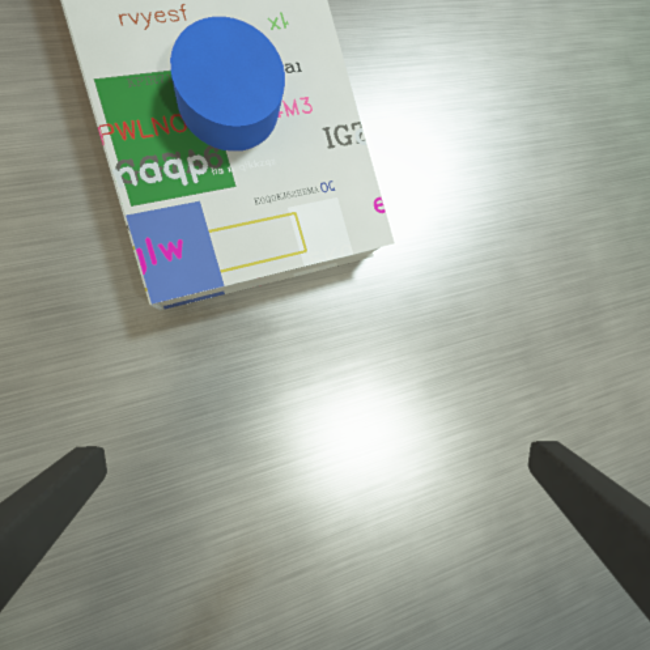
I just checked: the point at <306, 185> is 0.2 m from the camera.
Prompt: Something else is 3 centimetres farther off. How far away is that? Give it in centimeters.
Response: 23 centimetres

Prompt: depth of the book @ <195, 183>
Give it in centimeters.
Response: about 18.7 centimetres

